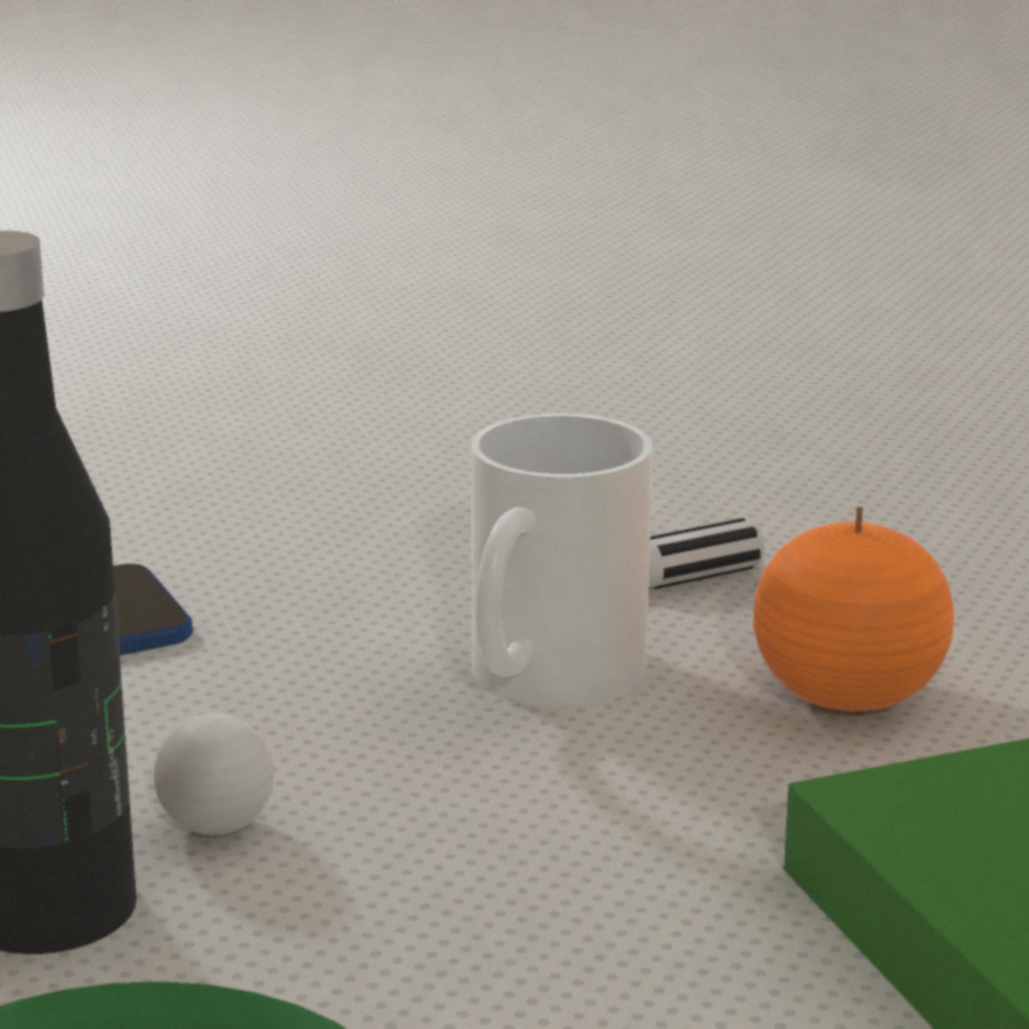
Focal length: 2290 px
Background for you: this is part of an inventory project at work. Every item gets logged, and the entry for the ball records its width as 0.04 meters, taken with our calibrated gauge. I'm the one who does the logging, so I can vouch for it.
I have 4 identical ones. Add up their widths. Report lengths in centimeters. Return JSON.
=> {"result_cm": 16}
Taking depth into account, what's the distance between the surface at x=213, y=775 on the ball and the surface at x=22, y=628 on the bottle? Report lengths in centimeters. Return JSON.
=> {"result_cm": 11.2}
